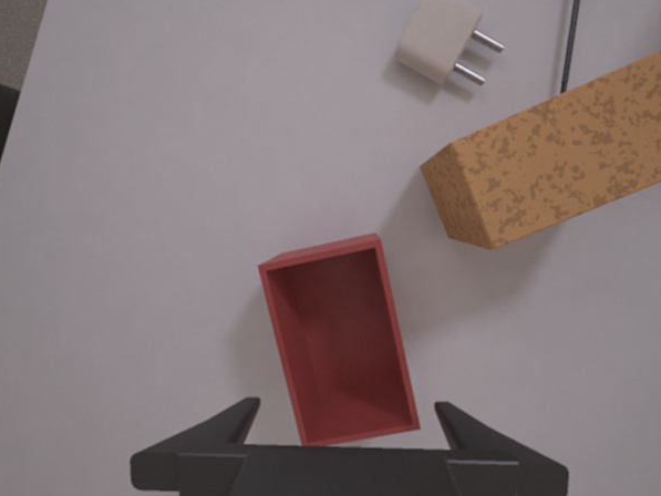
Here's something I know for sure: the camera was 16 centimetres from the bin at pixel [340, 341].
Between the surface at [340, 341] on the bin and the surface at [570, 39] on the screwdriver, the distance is 15 centimetres.
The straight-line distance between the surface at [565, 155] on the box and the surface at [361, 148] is 8 centimetres.
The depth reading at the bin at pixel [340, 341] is 16 centimetres.
